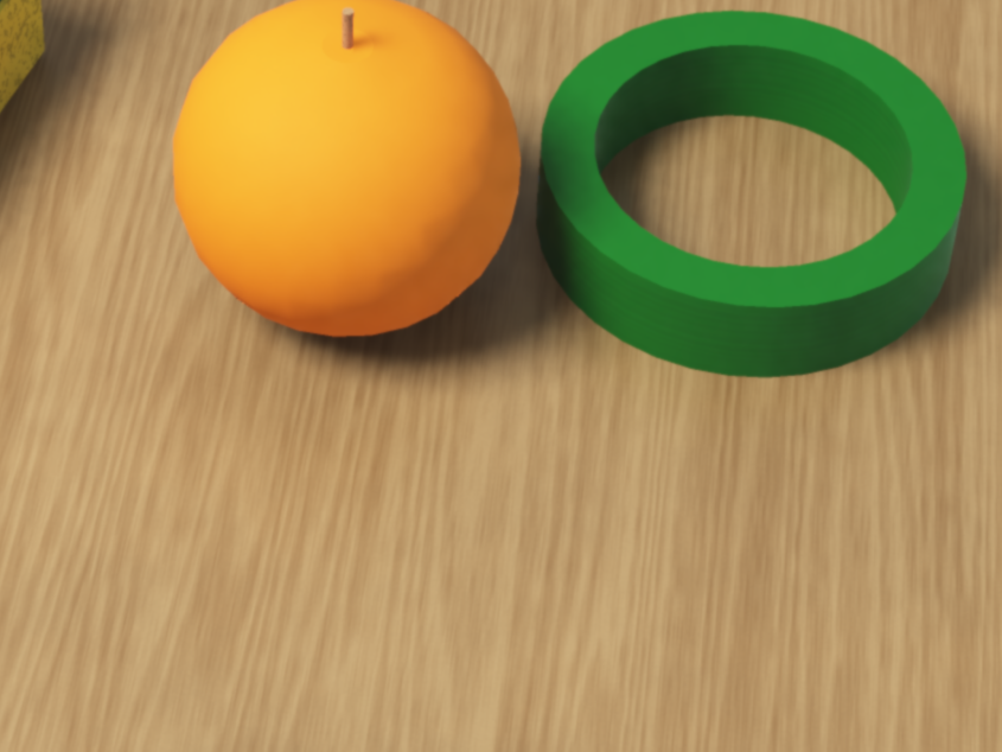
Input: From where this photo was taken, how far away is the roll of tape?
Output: 29.1in
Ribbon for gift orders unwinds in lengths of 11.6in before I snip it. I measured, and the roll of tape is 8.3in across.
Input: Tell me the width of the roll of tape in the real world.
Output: 8.3in
